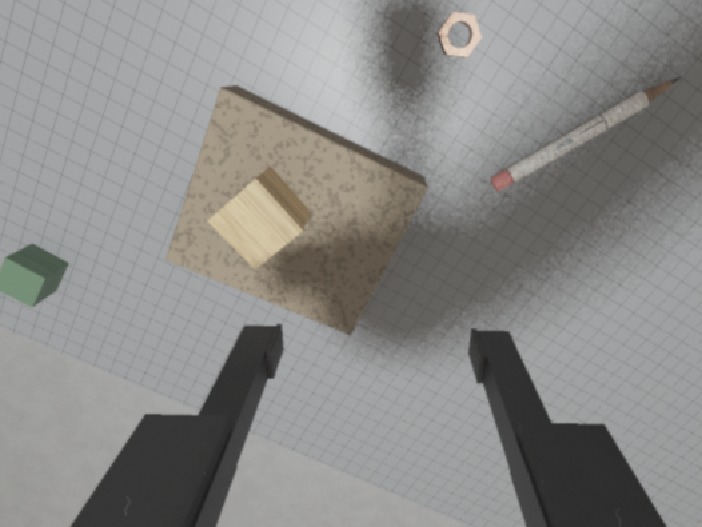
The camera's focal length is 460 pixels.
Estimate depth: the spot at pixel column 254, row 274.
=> about 27.3 cm
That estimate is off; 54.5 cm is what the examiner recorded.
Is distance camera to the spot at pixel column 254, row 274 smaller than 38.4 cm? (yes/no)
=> no
